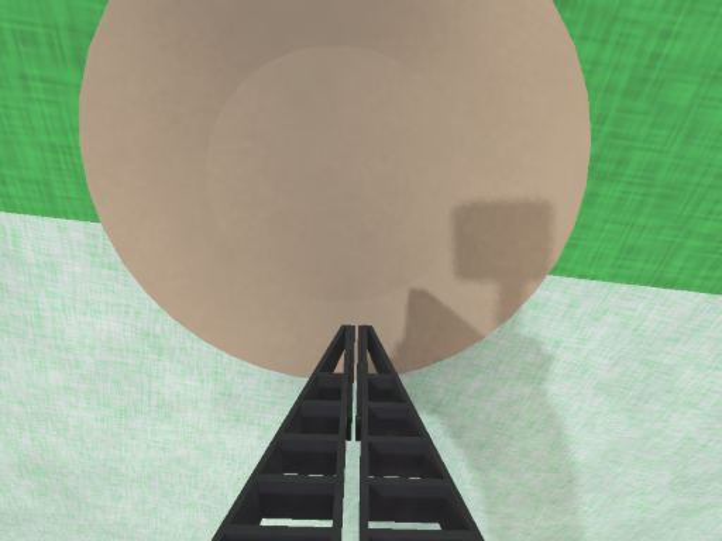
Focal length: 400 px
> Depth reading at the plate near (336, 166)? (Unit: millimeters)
About 225 millimeters
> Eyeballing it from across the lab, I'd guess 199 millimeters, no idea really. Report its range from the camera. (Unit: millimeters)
About 225 millimeters
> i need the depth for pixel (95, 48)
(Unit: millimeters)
About 179 millimeters
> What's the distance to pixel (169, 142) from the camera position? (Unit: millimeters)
About 213 millimeters
